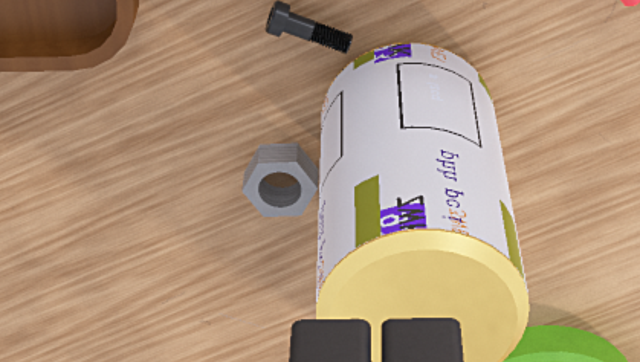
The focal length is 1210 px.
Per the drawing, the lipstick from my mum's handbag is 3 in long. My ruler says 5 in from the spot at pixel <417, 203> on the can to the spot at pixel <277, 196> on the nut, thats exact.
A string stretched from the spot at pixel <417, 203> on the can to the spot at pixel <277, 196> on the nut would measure 5 in.
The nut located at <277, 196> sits 19 in from the camera.
